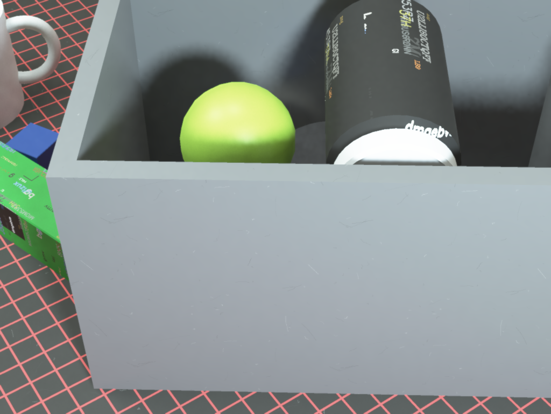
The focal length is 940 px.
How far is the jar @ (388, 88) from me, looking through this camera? 481mm
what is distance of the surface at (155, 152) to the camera 678mm
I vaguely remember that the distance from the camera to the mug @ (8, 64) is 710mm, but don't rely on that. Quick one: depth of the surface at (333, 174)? 445mm
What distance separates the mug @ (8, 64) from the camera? 722mm
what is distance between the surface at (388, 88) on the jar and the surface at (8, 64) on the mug 361mm
